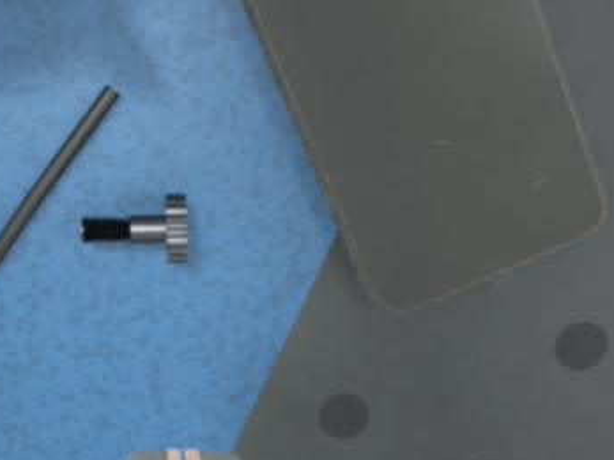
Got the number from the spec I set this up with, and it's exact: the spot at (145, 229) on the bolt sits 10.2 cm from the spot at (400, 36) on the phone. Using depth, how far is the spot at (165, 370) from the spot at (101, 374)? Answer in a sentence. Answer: The segment joining the spot at (165, 370) and the spot at (101, 374) has a length of 2.4 cm.
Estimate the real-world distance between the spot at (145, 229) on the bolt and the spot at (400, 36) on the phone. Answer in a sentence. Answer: In the real scene, the spot at (145, 229) on the bolt and the spot at (400, 36) on the phone are separated by 10.2 cm, point to point.
